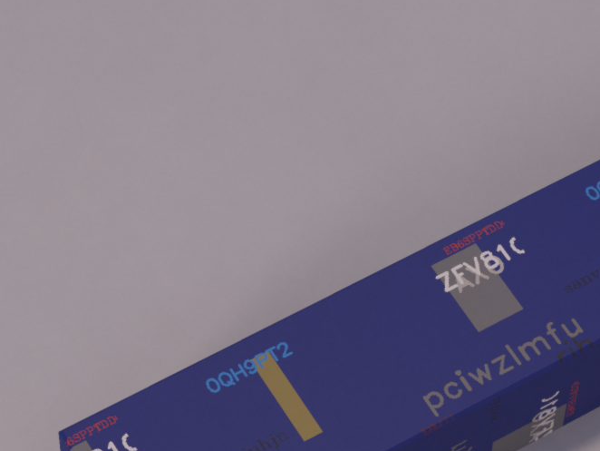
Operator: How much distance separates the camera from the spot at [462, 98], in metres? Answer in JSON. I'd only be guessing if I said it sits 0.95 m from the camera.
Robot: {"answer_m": 0.803}
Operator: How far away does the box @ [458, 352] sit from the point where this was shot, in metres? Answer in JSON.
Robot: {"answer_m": 0.721}
